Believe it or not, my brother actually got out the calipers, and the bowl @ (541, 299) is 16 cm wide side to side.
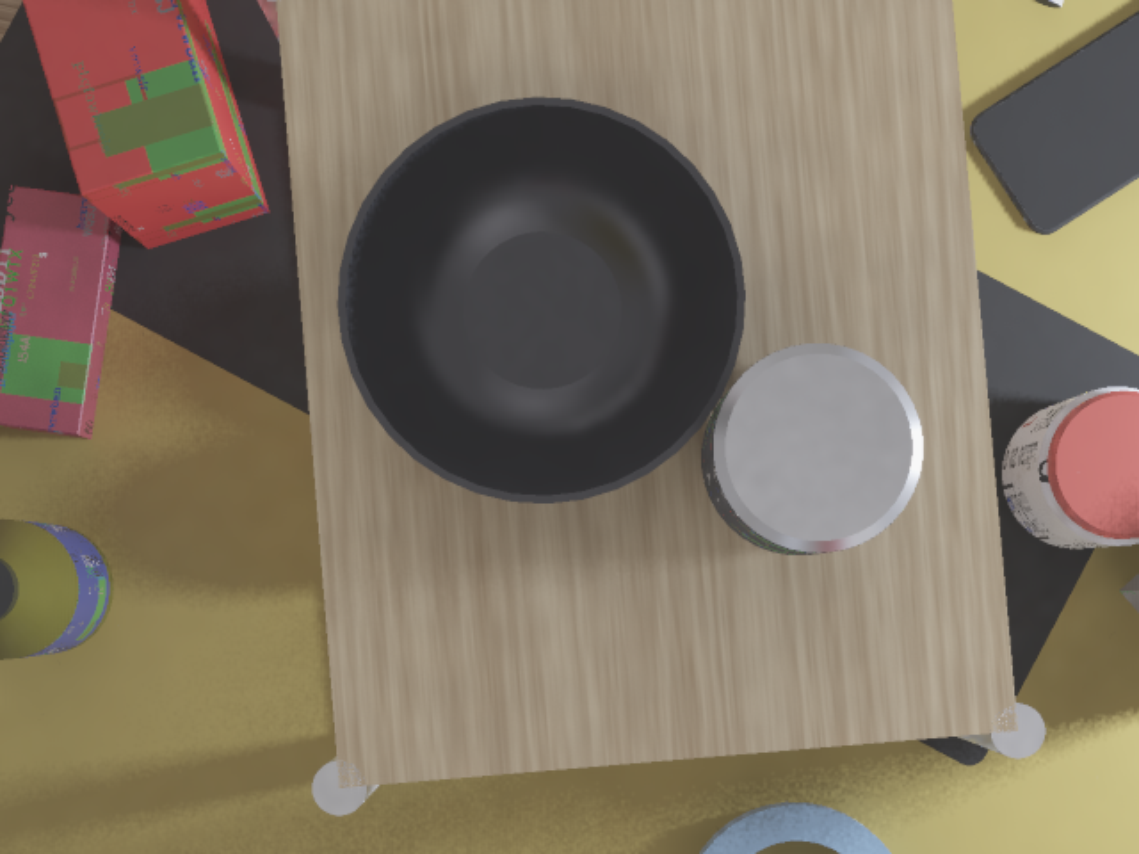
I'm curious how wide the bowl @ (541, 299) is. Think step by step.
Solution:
Physical size ≈ 16.0 cm, as given
Answer: 16.0 cm
